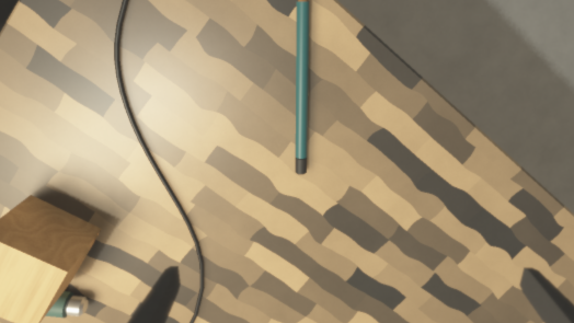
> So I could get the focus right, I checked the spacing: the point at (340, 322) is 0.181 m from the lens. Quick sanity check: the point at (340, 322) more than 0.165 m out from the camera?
yes
